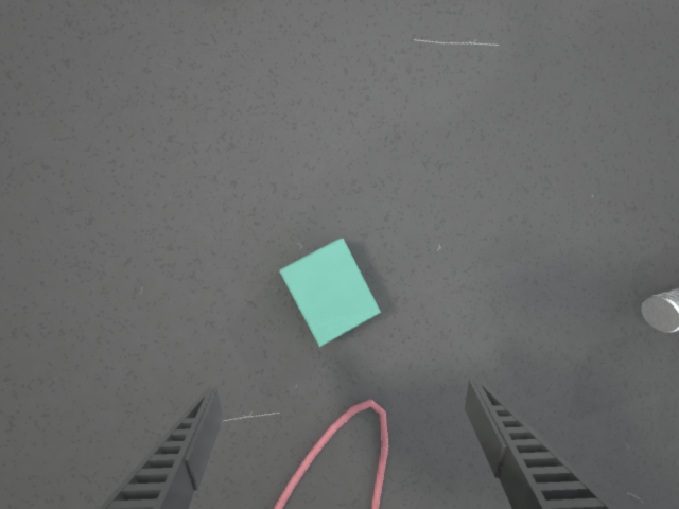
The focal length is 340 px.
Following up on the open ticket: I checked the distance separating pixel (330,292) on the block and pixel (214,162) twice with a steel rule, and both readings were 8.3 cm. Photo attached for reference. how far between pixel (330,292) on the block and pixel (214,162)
8.3 cm.
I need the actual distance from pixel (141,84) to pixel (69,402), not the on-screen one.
Around 14.8 cm.
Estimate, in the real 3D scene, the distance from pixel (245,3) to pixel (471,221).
Around 15.8 cm.
